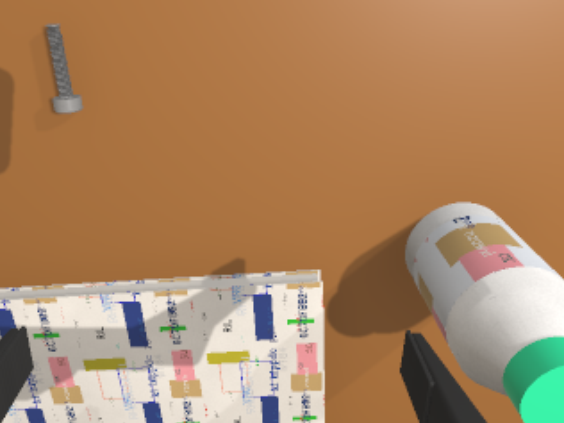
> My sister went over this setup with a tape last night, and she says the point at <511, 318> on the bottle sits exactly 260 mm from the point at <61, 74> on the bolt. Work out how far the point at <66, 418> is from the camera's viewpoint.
The z-distance from the camera to the point at <66, 418> is 377 mm.
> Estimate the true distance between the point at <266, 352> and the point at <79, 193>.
A string stretched from the point at <266, 352> to the point at <79, 193> would measure 162 mm.
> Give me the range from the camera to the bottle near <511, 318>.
The camera is separated from the bottle near <511, 318> by 246 mm.
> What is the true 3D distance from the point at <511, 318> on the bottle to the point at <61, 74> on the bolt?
The segment joining the point at <511, 318> on the bottle and the point at <61, 74> on the bolt has a length of 260 mm.
